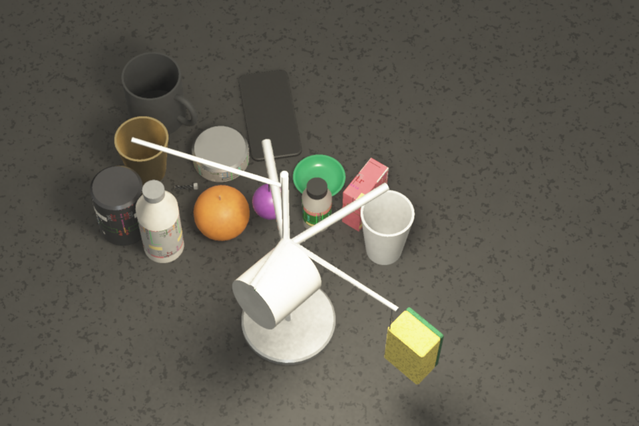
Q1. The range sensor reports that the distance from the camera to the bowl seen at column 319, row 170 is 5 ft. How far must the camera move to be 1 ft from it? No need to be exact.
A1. Going by the figure you gave, it's 4 ft.

